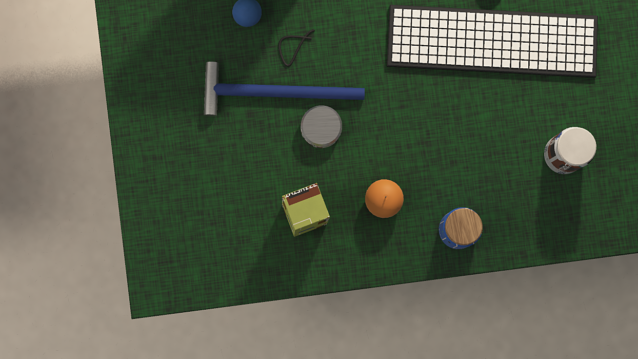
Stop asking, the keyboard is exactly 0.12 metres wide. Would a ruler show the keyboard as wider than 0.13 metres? No.
